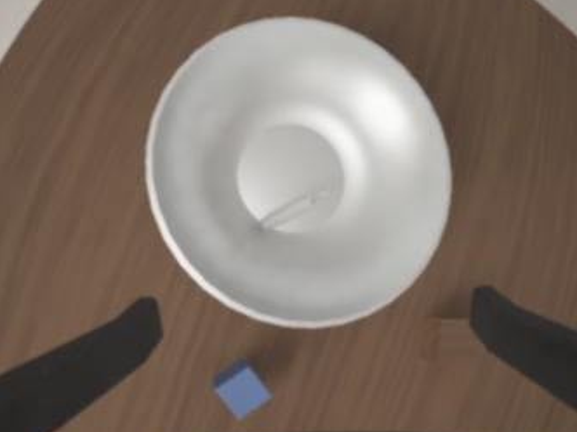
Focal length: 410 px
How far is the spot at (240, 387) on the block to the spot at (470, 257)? 20.3 centimeters
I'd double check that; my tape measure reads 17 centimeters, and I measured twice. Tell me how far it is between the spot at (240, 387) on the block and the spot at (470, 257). 17 centimeters
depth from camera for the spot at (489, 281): 26 centimeters
